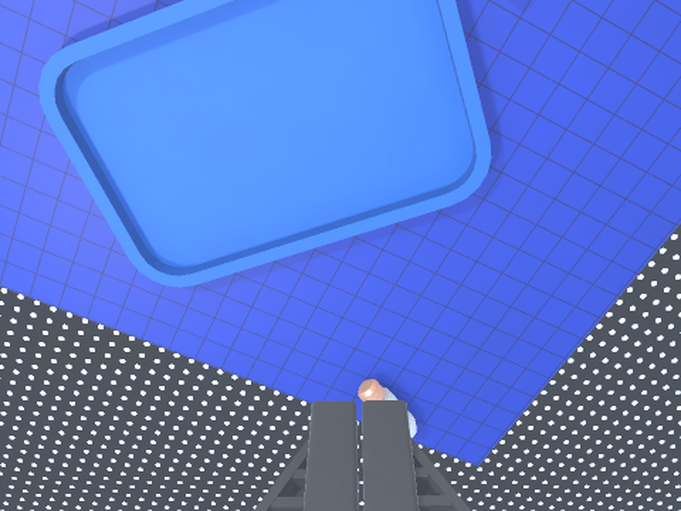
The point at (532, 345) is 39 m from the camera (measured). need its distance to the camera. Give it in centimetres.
About 39 centimetres, going by the photo. Is 39 m a typo?
